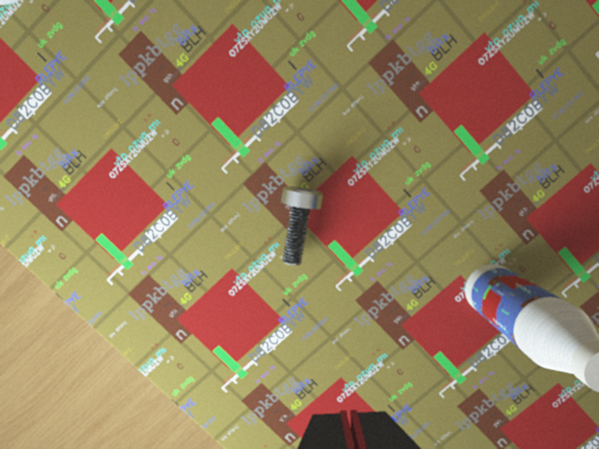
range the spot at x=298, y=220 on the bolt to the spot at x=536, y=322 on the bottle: 0.21 metres
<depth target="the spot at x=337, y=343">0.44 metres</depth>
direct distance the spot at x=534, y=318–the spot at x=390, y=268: 0.14 metres
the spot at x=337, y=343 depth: 0.44 metres
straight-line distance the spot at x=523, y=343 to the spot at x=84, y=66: 0.45 metres
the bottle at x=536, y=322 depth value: 0.31 metres
